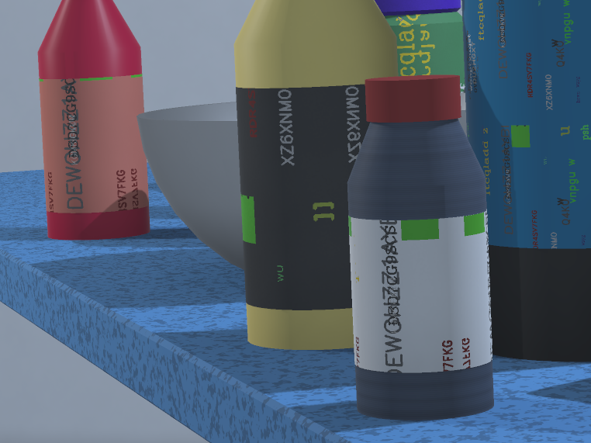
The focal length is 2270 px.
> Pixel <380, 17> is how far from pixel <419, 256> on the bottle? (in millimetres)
179 millimeters
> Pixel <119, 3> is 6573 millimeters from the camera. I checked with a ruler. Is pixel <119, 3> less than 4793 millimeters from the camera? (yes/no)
No
